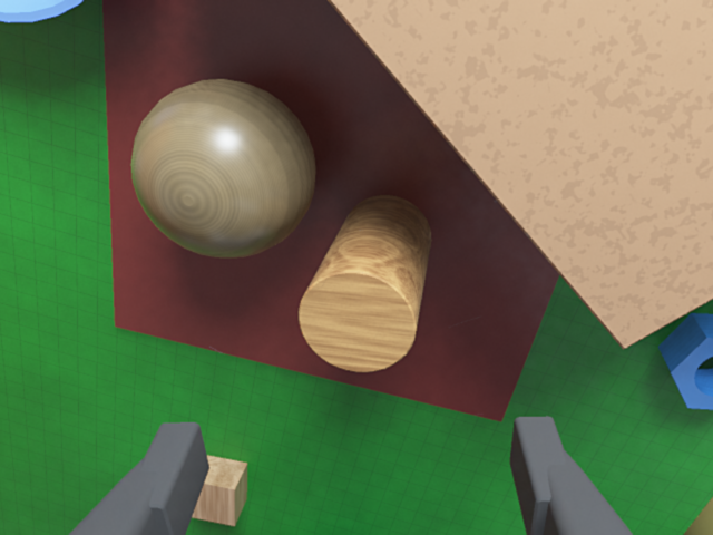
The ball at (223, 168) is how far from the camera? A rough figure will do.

19 cm

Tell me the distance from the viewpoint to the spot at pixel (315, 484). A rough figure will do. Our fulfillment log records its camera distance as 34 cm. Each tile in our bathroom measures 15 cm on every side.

34 cm

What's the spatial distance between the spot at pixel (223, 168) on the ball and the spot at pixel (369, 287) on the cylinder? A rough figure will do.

6 cm

